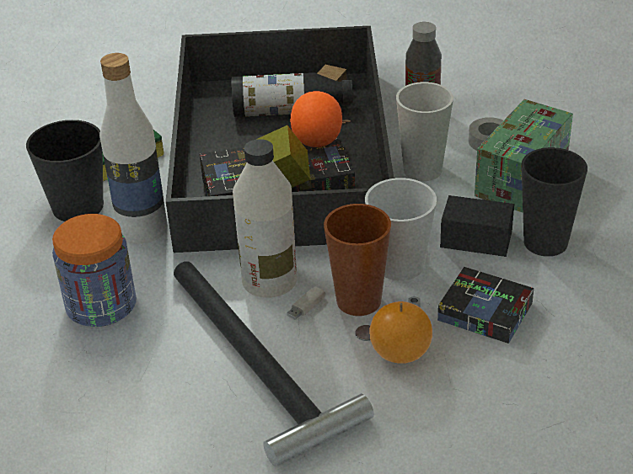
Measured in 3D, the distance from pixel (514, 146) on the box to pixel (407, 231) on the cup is 21 cm.
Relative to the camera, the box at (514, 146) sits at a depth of 140 cm.
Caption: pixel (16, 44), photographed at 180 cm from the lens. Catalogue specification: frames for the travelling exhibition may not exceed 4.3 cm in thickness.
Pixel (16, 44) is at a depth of 180 cm.
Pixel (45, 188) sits 142 cm from the camera.
